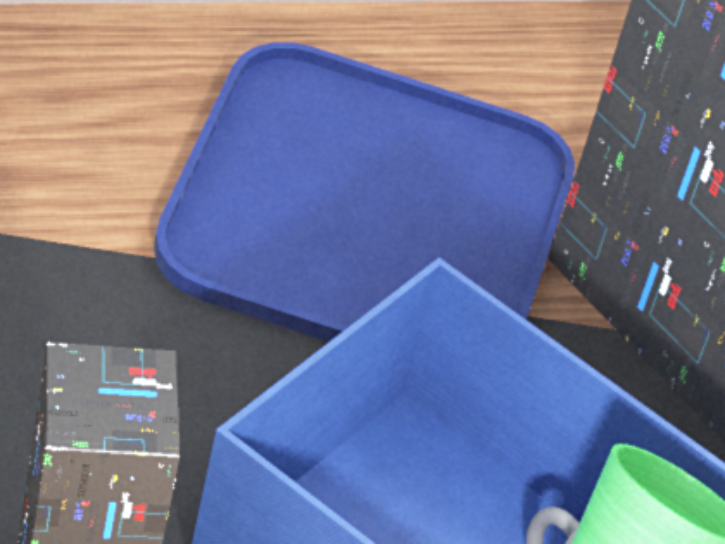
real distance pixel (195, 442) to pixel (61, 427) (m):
0.3
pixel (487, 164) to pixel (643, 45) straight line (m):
0.2
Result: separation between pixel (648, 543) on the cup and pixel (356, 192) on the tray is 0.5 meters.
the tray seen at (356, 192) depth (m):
2.1
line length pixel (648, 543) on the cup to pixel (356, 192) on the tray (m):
0.5
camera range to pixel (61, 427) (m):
1.6
